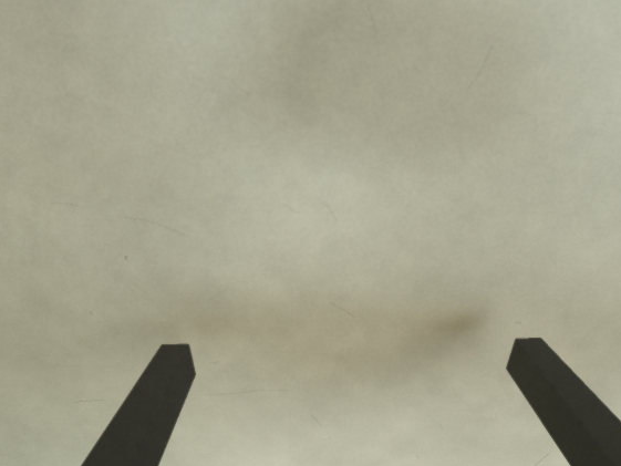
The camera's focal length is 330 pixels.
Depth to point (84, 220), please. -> 9.5cm.
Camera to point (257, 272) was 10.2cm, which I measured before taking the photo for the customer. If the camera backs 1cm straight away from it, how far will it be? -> 11.2cm.
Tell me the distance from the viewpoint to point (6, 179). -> 9cm.
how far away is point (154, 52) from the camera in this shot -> 7.4cm.
